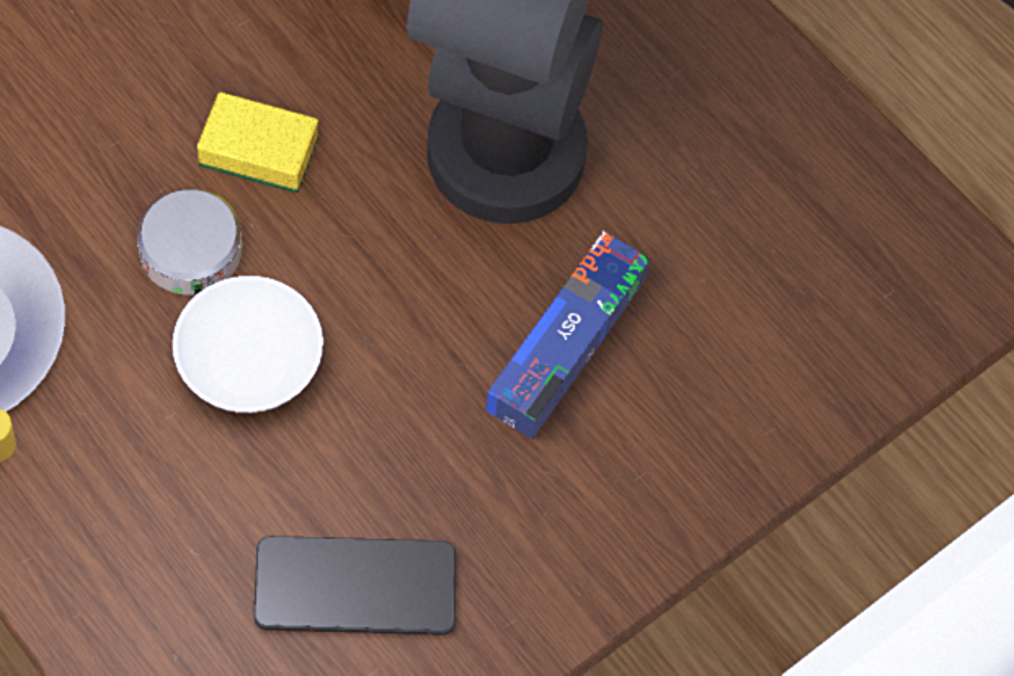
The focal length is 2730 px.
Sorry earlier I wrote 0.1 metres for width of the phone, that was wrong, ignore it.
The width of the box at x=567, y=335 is 0.05 metres.
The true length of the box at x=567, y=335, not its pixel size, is 0.18 metres.
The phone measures 0.07 metres across.
